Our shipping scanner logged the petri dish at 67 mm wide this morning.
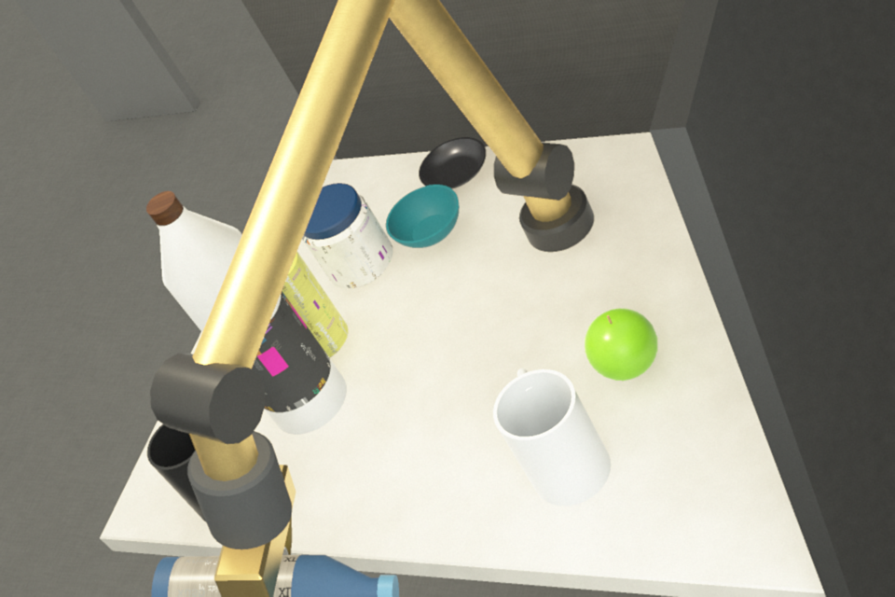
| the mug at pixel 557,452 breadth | 74 mm |
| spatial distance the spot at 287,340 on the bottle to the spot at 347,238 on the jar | 184 mm |
